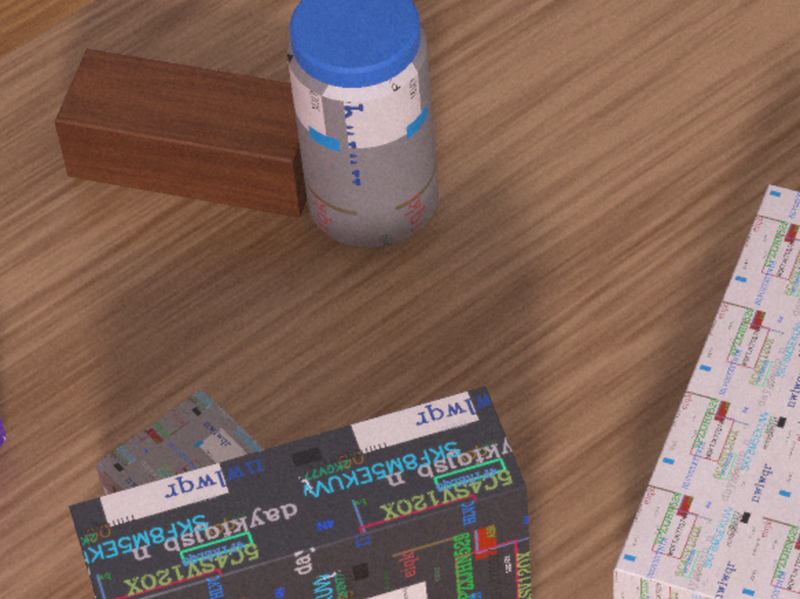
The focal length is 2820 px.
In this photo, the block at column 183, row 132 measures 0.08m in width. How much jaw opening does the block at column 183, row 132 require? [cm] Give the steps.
Actual size = 8.0 cm, as given
Answer: 8.0 cm
